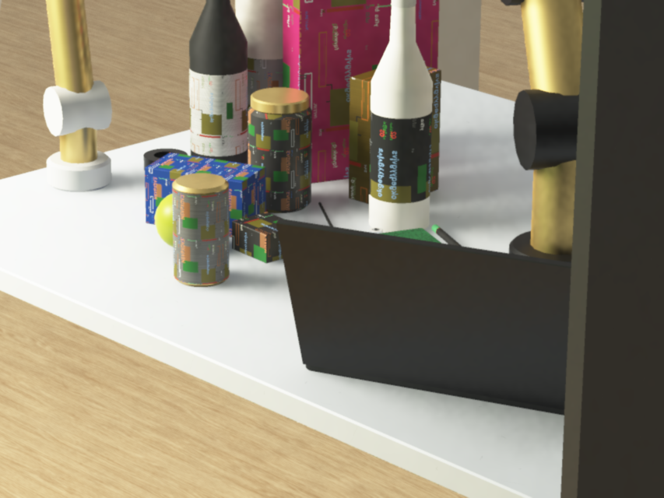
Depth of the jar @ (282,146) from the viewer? approx. 3.04 metres
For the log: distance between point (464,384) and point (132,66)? approx. 4.47 metres
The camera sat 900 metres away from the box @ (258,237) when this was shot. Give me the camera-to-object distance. It looks closer to 2.91 metres, so I'd double-check that 900 metres.
